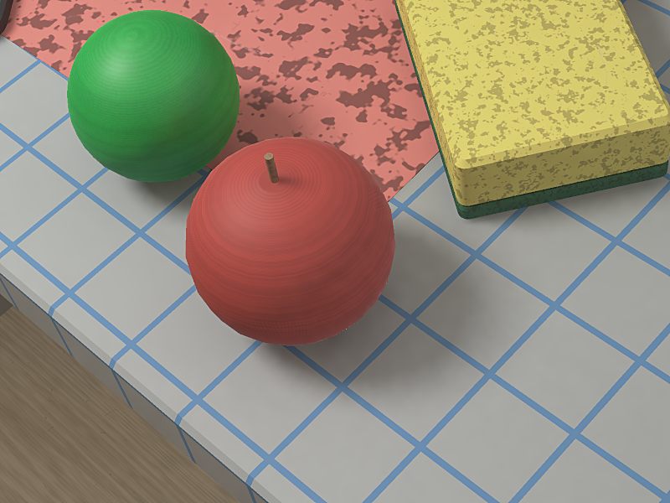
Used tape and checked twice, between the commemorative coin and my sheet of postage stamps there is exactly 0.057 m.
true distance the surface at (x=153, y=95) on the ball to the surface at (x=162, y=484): 1.05 m.
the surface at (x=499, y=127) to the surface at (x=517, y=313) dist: 0.058 m.
